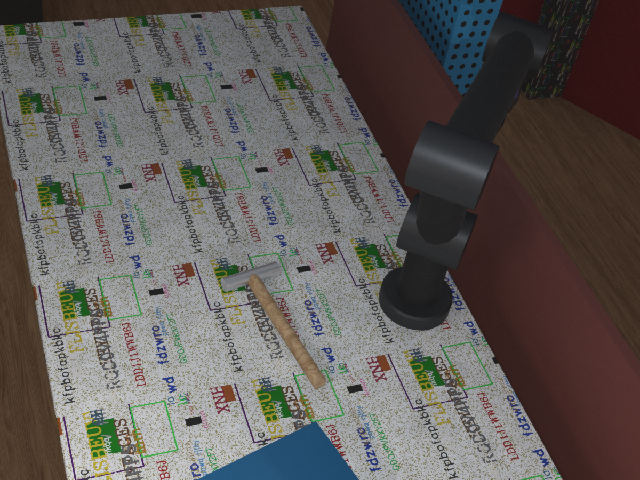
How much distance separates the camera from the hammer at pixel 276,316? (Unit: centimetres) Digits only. 174
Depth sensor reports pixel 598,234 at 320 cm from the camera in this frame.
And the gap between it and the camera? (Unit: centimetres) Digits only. 320
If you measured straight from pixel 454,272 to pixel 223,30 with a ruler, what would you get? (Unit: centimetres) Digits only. 81
